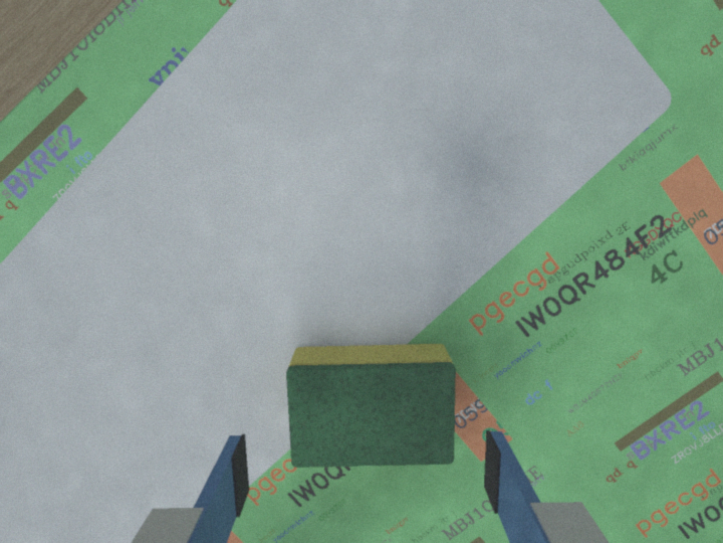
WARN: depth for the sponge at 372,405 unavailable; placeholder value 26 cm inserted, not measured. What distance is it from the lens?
24.9 cm
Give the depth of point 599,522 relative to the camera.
30.5 cm
